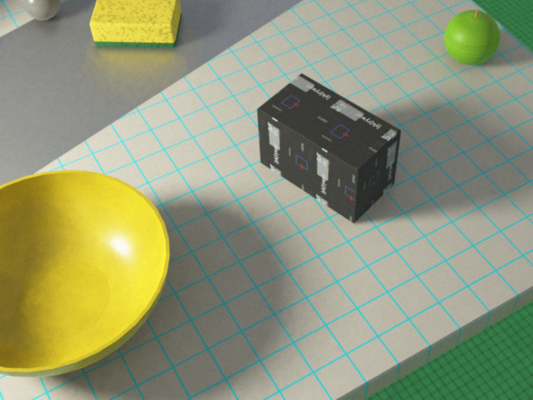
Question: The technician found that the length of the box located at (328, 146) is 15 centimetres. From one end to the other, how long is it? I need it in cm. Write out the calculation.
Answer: Physical span ~ 15.0 cm, as given
No estimate is needed, so the answer is 15.0 cm.
